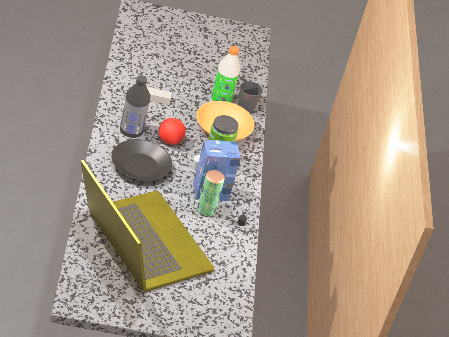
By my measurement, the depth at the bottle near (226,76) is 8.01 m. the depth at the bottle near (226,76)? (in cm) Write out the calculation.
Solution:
Depth = 801.0 cm (as stated)
No estimate is needed, so the answer is 801.0 cm.
